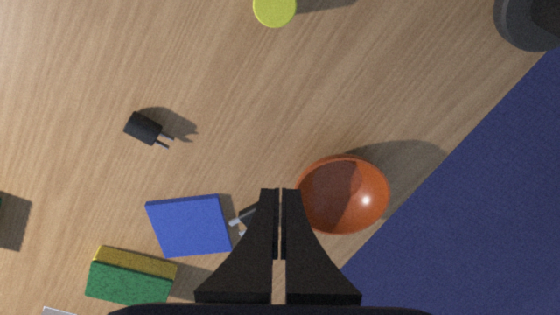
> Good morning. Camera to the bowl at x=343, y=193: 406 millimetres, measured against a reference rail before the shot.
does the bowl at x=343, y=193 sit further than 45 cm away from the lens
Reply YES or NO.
NO
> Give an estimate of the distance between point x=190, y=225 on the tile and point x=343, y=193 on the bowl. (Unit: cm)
15.5 cm
